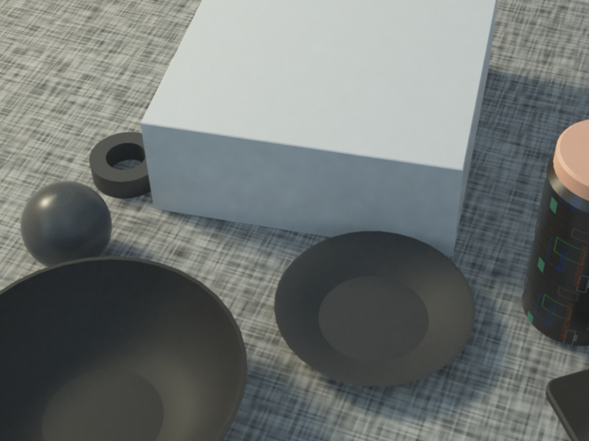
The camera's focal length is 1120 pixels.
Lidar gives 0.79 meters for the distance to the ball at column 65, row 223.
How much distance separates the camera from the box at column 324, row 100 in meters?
0.827 meters.

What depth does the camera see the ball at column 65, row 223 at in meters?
0.79 meters.

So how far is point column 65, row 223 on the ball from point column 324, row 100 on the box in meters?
0.209 meters.

